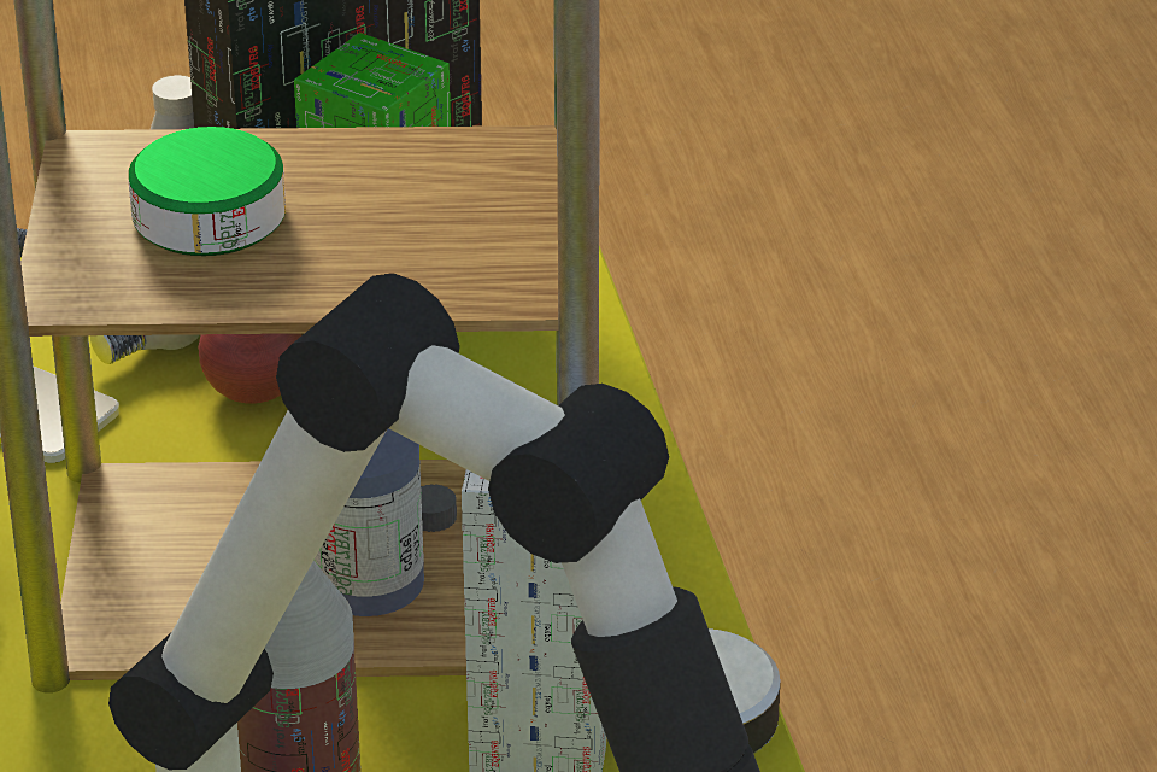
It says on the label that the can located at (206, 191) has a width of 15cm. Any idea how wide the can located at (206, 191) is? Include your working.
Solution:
Real span = 15.0 cm (your figure)
Answer: 15.0 cm
